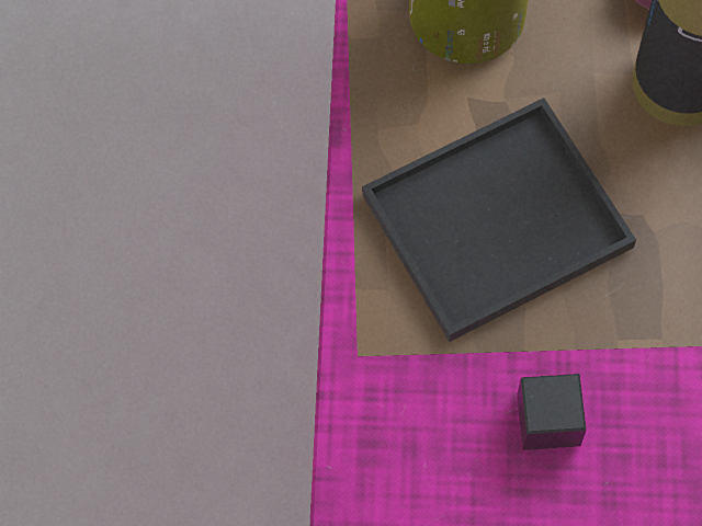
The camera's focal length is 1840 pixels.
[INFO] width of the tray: 0.115 metres
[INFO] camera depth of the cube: 0.926 metres
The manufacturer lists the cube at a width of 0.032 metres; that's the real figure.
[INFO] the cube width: 0.032 metres
